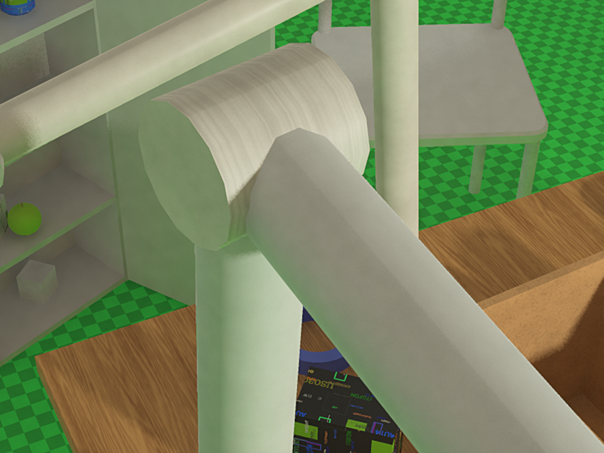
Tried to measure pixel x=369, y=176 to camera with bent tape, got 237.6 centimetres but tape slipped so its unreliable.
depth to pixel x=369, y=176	289.2 centimetres
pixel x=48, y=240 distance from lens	233.2 centimetres
